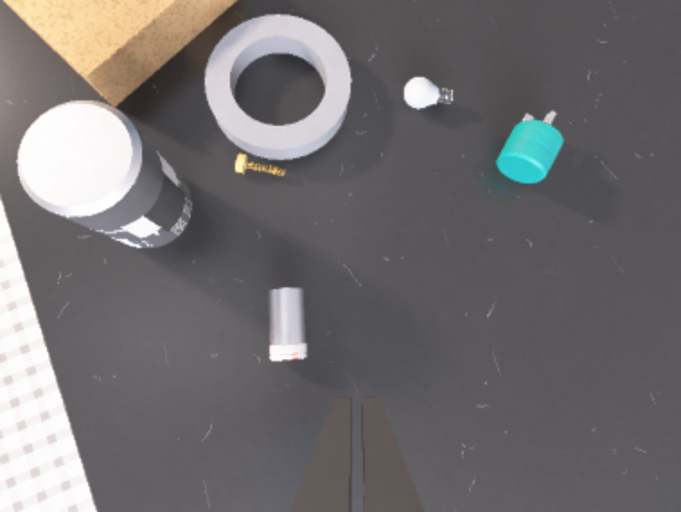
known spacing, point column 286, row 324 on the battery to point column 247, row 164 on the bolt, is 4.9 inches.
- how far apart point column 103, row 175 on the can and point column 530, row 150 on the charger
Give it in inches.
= 10.9
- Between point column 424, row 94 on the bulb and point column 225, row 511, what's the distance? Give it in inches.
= 13.1
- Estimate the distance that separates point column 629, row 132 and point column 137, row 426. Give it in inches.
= 17.4
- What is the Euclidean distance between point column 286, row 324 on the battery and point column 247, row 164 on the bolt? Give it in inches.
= 4.9
